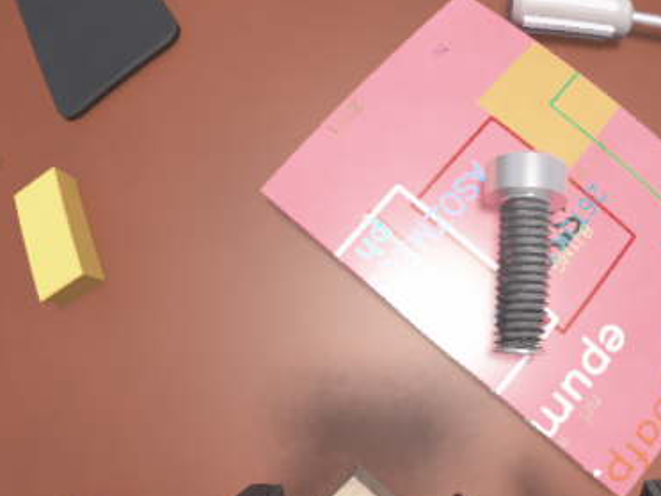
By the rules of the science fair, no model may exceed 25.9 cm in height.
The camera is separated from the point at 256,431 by 20.2 cm.
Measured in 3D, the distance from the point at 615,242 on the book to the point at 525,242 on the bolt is 5 cm.
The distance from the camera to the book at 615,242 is 18.4 cm.
